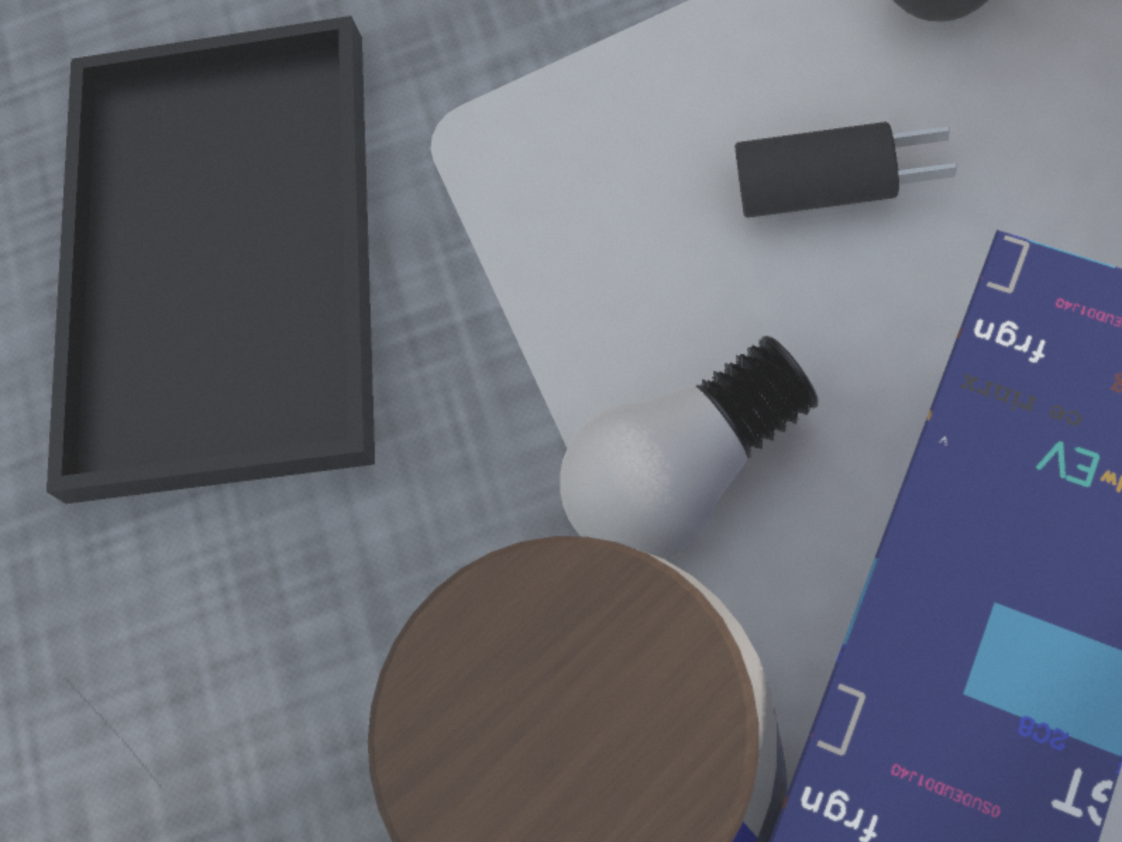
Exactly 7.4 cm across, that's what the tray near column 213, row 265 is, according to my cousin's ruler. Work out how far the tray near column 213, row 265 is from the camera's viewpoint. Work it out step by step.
Real span ≈ 7.4 cm (as stated)
Endpoints: (59, 264), (368, 254)
Apparent span = √((368 - 59)² + (264 - 254)²) = 309 px
Focal length ≈ 1560 px
Distance = focal length × real span / apparent span = 1560 × 7.4 / 309 = 37.4 cm
